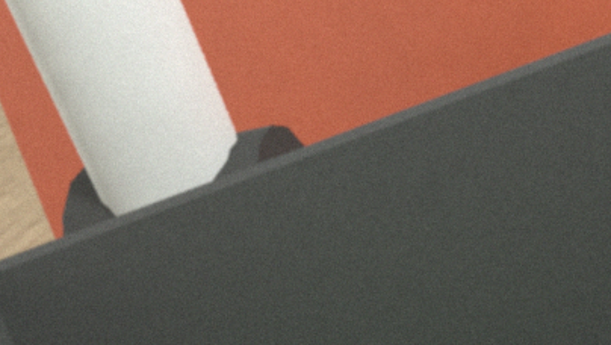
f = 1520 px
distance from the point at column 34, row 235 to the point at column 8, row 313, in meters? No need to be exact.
3.7

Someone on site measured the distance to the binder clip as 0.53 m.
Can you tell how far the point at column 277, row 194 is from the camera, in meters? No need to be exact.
0.63

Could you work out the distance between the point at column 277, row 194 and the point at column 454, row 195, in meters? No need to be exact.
0.08

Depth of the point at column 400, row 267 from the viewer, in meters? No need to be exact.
0.65

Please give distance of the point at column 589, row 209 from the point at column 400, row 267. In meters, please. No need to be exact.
0.09

